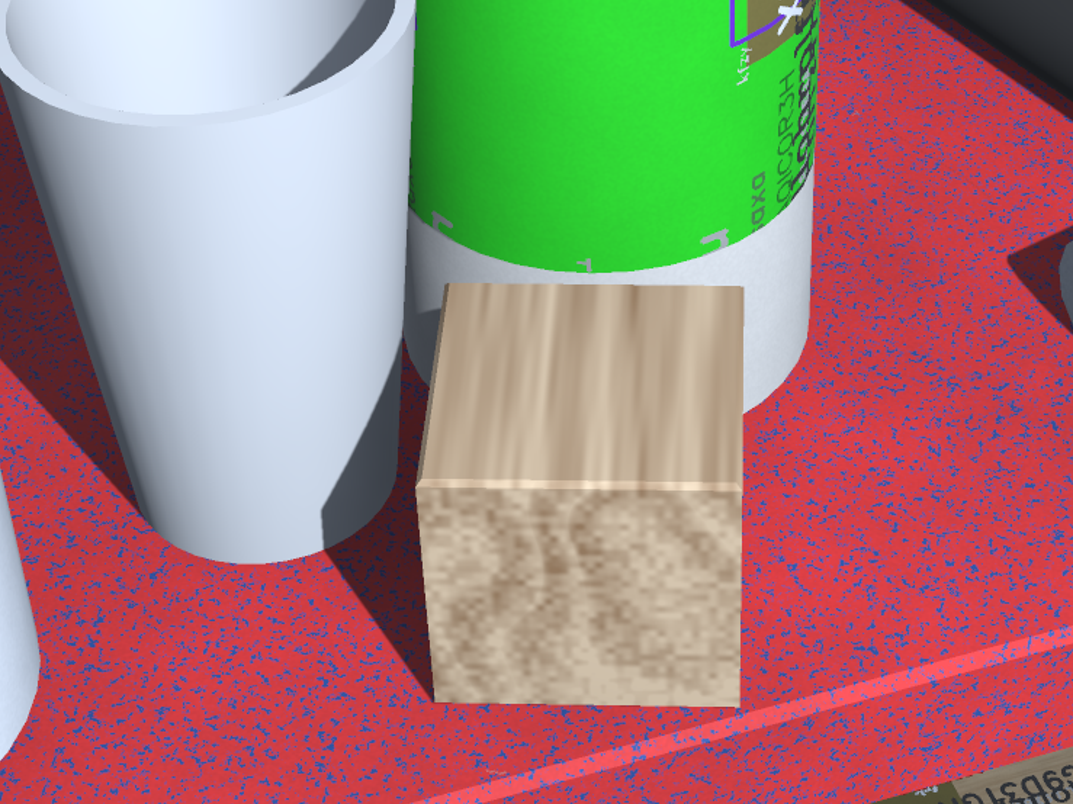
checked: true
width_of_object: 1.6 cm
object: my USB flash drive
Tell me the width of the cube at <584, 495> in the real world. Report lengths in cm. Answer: Somewhere near 4.8 cm.
